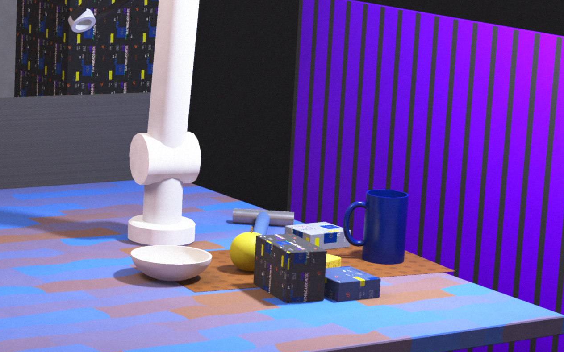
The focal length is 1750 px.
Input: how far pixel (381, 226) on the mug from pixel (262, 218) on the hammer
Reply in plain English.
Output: It comes to 0.28 m.
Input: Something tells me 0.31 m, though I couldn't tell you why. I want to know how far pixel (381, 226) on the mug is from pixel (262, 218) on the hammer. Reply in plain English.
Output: Roughly 0.28 m.
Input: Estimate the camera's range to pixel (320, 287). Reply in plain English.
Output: I'd say 2.66 m.
